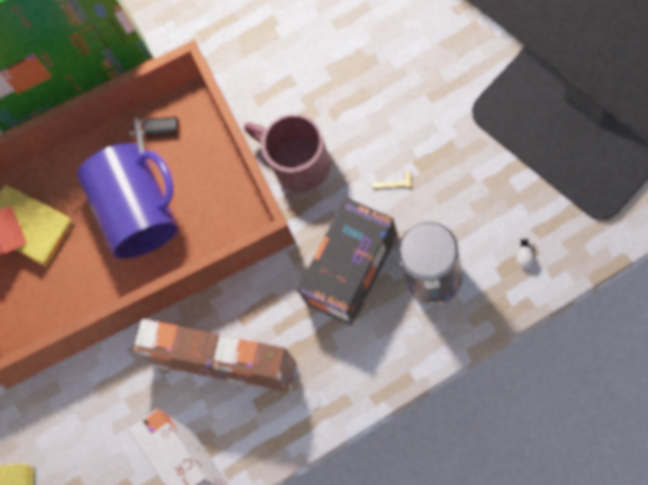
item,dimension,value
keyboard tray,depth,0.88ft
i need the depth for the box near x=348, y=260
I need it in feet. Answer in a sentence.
Its depth is about 5.2ft.

